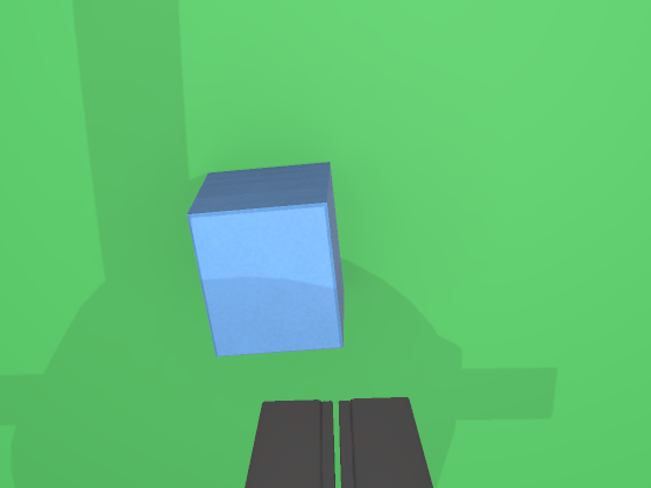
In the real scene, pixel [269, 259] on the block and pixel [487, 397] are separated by 3 in, point to point.
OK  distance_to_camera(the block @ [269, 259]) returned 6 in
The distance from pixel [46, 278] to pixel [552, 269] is 5 in.
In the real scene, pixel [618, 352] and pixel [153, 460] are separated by 5 in, point to point.
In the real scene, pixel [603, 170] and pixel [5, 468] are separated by 7 in, point to point.
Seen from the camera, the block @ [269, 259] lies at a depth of 6 in.
